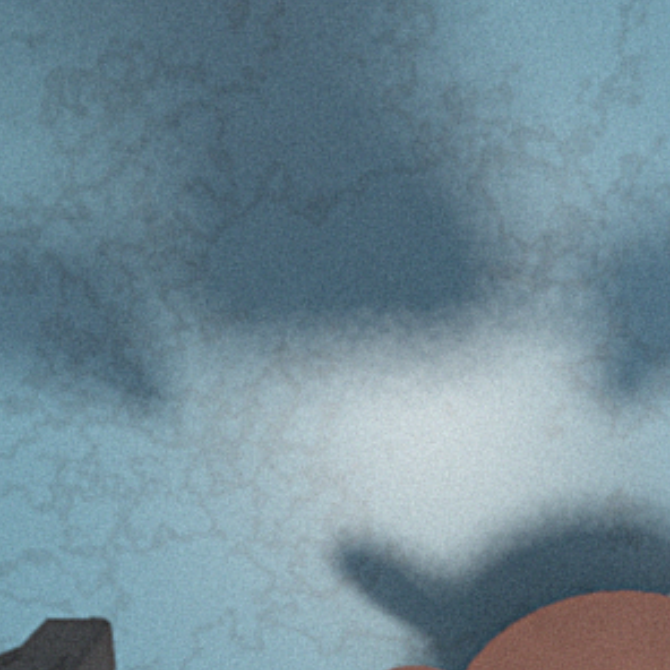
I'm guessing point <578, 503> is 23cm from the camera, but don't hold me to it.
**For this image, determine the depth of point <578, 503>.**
~17.2cm

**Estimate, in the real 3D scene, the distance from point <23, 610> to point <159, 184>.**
~11.3cm

